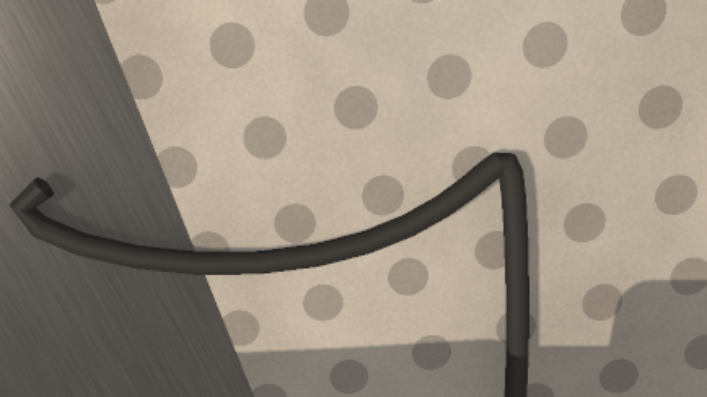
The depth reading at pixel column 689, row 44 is 158 mm.
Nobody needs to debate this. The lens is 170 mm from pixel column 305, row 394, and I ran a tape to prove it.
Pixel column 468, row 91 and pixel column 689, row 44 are 44 mm apart.
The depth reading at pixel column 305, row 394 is 170 mm.
